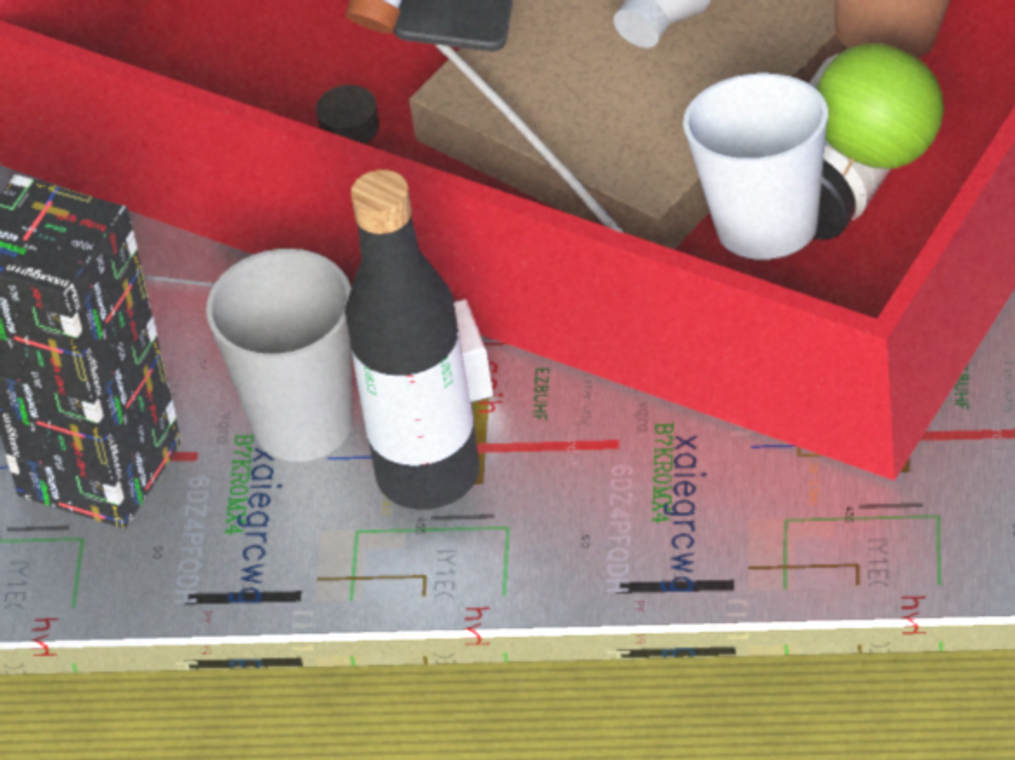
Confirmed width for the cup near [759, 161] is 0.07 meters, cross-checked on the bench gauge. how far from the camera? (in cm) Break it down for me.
Physical size ≈ 7.0 cm, as given
Edge pixels: (697, 167), (821, 167)
Apparent size = 821 − 697 = 124 px
Focal length ≈ 4810 px
Depth = focal length × physical size ÷ apparent size = 4810 × 7.0 ÷ 124 = 271.5 cm
